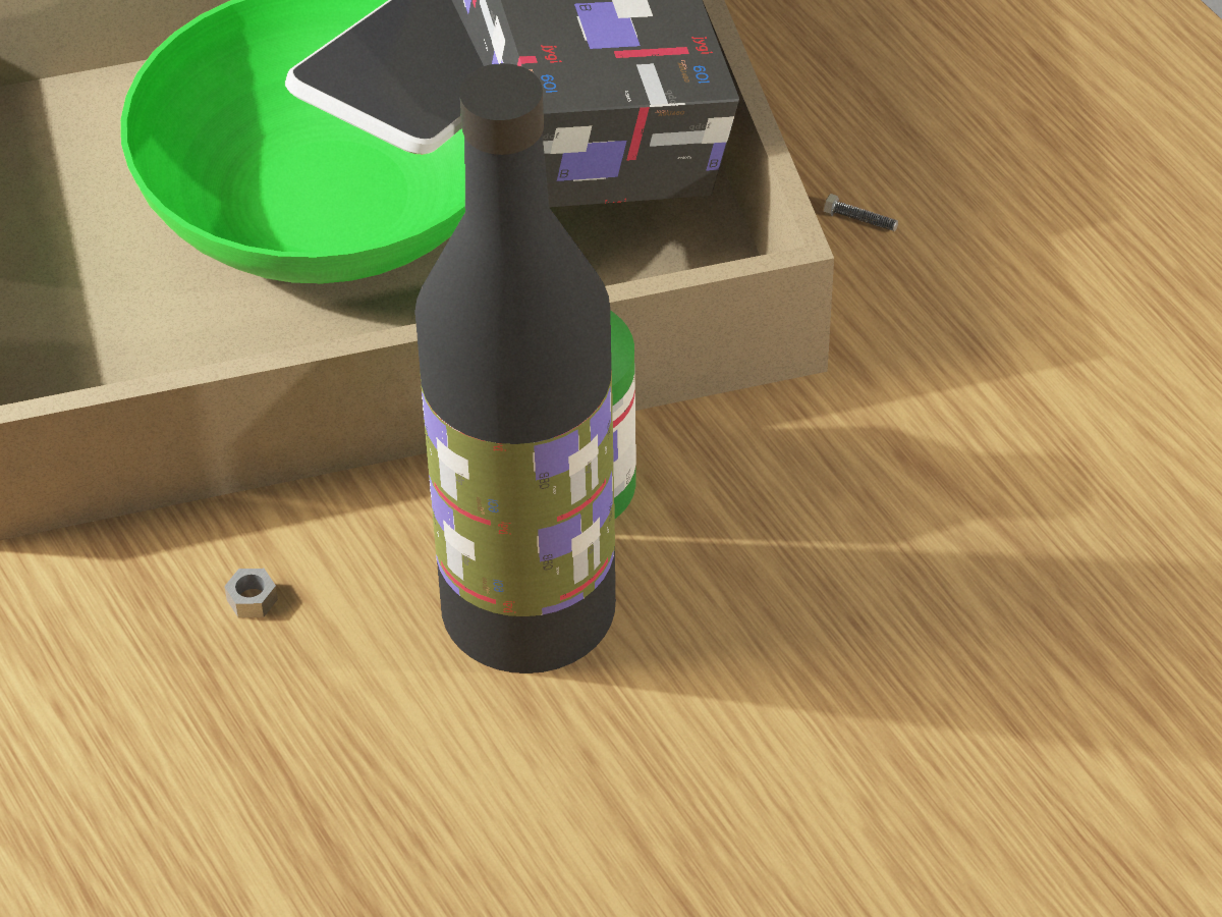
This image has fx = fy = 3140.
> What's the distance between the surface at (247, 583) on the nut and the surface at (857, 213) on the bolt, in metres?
0.35 m
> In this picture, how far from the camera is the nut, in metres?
1.37 m
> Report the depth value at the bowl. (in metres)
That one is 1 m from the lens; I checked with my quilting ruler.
1 m
